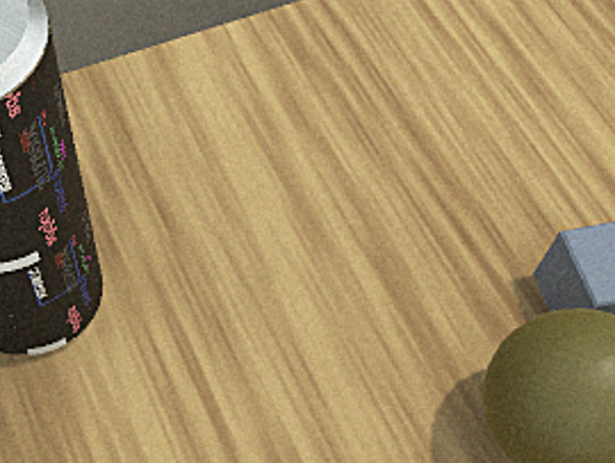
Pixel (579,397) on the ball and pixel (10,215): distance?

Roughly 0.168 m.

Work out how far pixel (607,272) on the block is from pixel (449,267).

Roughly 0.057 m.

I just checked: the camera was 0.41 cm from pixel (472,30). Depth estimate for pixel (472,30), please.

0.41 cm can't be right. It looks like about 0.415 m.

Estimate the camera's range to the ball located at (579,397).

Roughly 0.262 m.

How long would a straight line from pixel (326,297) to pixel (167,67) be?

Roughly 0.128 m.

